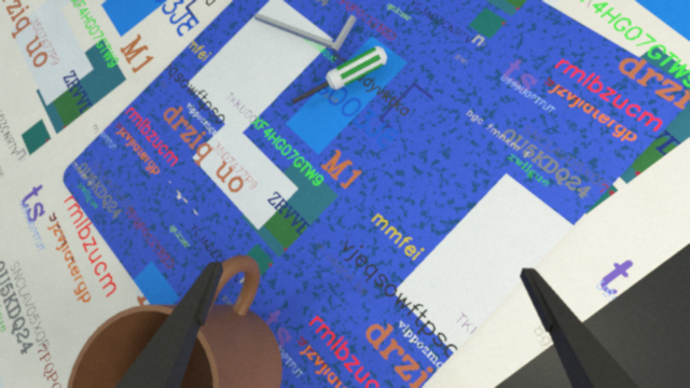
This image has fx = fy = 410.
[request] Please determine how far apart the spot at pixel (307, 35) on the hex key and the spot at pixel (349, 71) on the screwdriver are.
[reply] 56 millimeters
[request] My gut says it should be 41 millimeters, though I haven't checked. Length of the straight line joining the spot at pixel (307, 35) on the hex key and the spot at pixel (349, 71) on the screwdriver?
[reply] 56 millimeters
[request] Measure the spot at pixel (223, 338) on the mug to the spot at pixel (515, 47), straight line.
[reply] 268 millimeters
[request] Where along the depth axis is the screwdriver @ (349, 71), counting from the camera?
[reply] 299 millimeters
